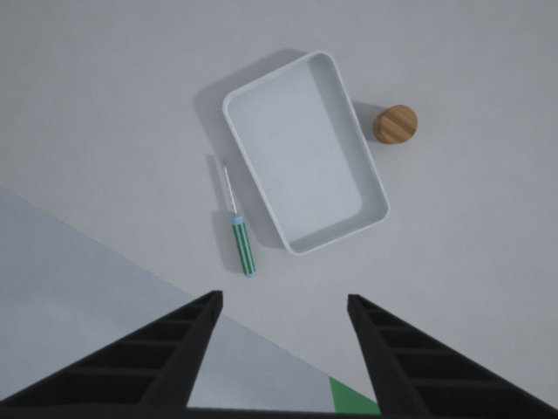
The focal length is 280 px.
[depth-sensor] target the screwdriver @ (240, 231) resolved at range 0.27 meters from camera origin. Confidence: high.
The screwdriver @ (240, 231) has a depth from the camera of 0.27 meters.
